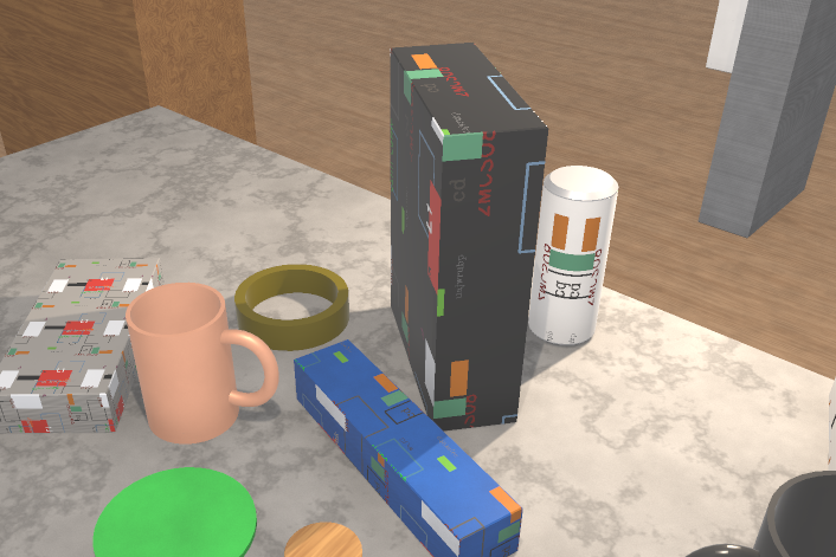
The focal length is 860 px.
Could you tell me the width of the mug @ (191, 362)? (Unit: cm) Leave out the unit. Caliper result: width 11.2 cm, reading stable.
11.2
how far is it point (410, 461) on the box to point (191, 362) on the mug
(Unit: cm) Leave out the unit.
19.7
